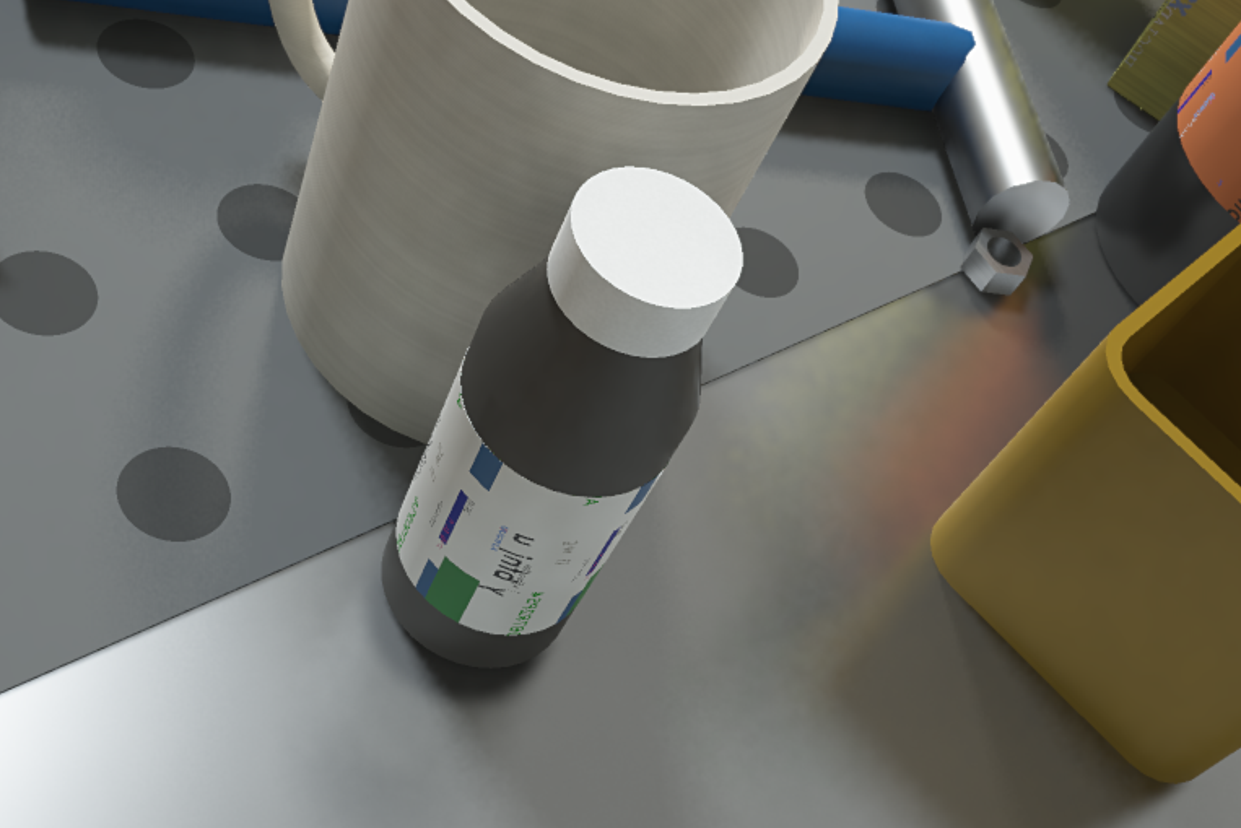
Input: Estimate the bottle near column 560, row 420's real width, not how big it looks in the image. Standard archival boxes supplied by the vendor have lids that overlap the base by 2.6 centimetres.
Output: roughly 4 centimetres
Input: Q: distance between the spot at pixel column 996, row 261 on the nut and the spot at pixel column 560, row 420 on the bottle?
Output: Roughly 23.2 centimetres.
